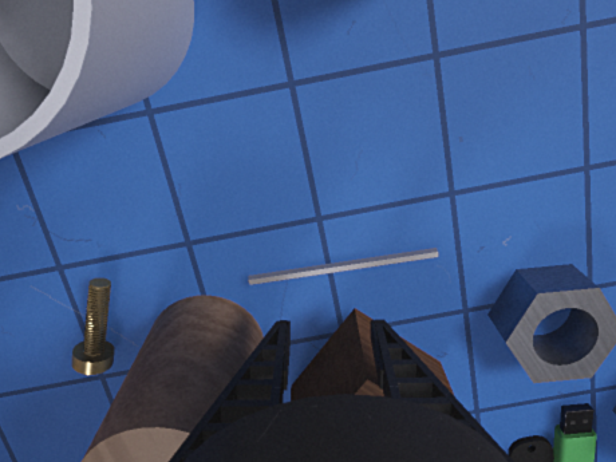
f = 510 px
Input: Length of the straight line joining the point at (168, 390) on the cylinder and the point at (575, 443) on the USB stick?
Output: 17.6 cm
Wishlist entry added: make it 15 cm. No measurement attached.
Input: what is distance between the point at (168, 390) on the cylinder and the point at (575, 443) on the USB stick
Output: 17.6 cm
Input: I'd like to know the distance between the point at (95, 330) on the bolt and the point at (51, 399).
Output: 5 cm
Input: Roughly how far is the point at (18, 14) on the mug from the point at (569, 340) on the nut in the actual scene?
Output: 23 cm
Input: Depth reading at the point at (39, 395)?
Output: 22.2 cm
